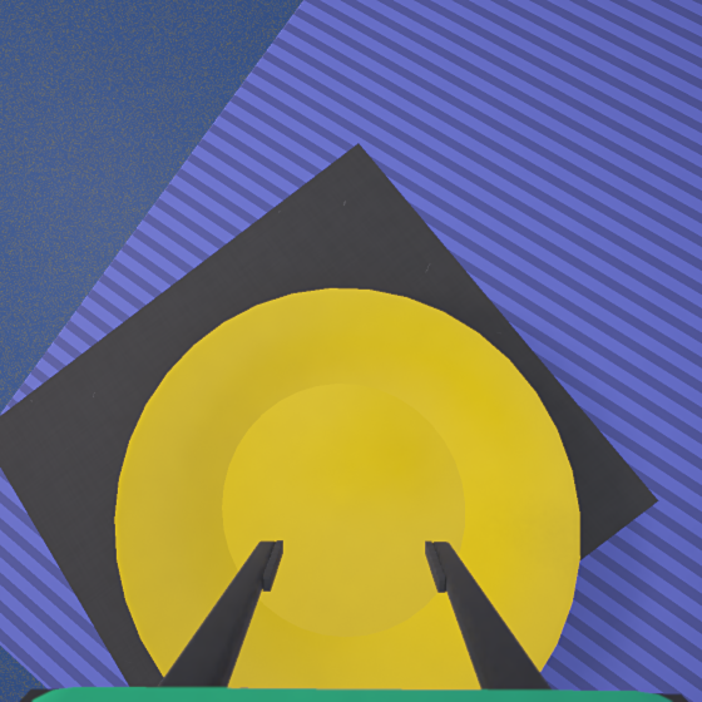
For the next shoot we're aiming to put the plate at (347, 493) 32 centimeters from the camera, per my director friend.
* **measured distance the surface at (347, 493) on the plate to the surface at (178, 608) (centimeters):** 9.3
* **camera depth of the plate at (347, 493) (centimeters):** 19.2
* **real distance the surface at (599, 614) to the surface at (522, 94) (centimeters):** 26.2
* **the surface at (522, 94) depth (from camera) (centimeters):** 21.1
